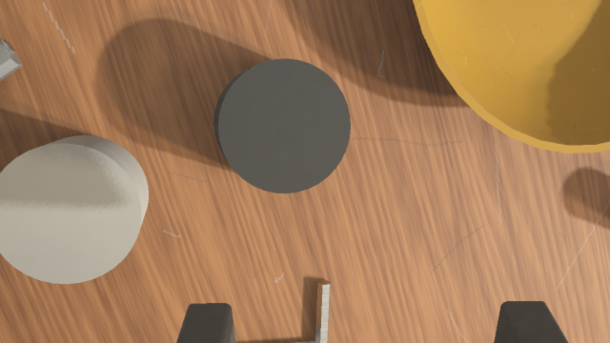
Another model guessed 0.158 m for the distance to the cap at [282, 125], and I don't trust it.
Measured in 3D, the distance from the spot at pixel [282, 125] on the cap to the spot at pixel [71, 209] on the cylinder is 0.071 m.
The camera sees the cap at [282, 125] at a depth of 0.174 m.
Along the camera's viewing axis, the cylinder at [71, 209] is 0.157 m out.
